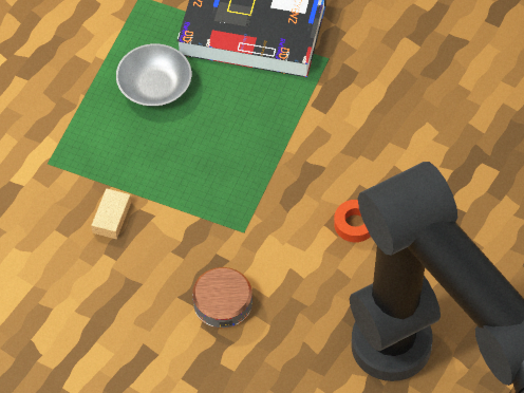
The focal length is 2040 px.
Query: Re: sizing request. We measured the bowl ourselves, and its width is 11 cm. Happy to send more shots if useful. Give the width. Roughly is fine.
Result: 11 cm
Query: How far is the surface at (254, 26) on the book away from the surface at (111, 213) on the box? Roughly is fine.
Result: 38 cm
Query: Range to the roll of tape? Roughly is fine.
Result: 291 cm
